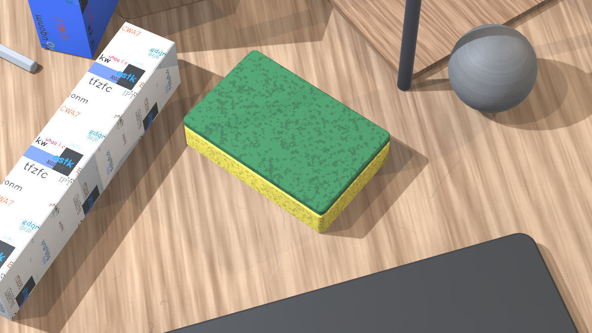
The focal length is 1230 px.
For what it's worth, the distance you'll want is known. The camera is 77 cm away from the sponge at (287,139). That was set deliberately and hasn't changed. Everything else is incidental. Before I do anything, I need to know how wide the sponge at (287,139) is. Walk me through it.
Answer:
Distance ≈ 77.0 cm, as given
Edges: (252, 188), (319, 89)
Size in the image = √((319 − 252)² + (188 − 89)²) = 120 px
Actual size = distance × size in the image / focal length = 77.0 × 120 / 1230 = 7.5 cm
